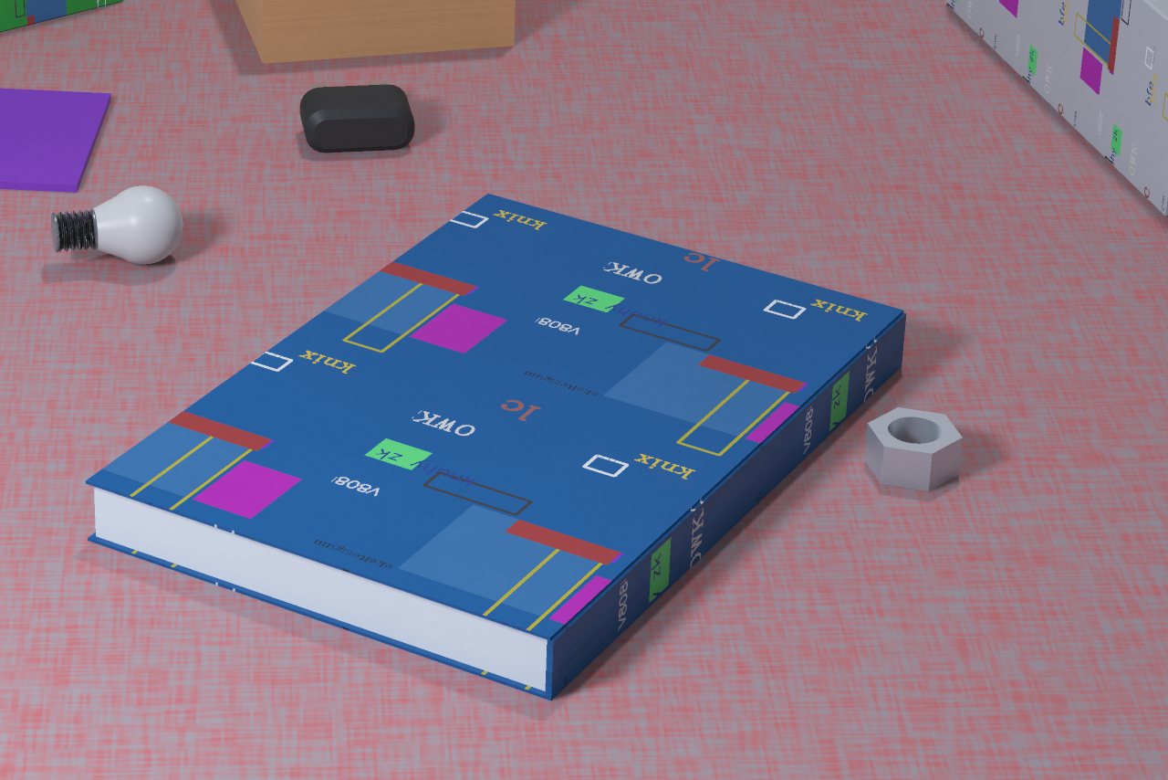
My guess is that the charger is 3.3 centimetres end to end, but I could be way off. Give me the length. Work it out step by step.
Depth ≈ 128.3 cm
Opposite edges: (301, 119), (411, 114)
Size in the image = √((411 - 301)² + (119 - 114)²) = 110 px
Focal length ≈ 3570 px
Actual size = depth × size in the image / focal length = 128.3 × 110 / 3570 = 4.0 cm
